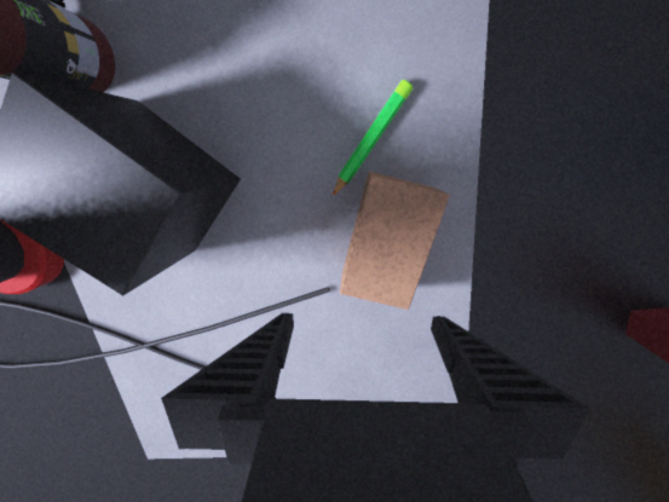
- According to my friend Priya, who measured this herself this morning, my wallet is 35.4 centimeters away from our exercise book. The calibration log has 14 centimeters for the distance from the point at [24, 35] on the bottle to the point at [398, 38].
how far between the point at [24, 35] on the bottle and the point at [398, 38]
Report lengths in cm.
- 14 centimeters
